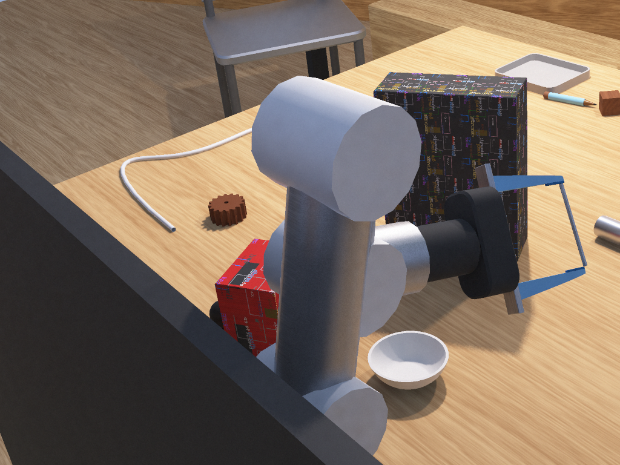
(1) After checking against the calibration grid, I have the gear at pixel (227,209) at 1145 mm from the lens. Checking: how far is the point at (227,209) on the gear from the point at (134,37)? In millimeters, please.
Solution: 2918 mm
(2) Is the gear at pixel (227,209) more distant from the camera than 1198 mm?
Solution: no
